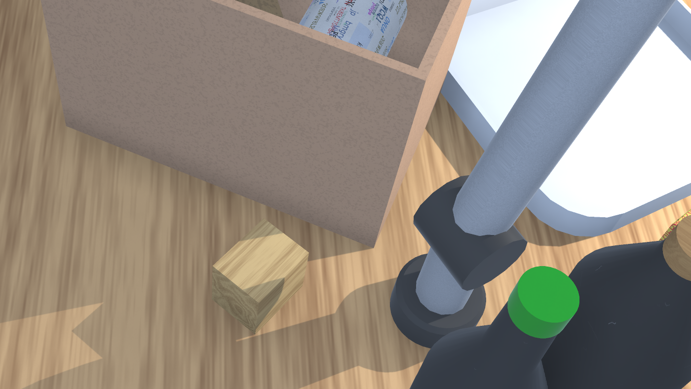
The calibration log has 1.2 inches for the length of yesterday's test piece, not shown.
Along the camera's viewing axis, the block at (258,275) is 26.8 inches out.
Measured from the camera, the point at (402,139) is 25.6 inches away.
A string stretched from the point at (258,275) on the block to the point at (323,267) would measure 3.5 inches.
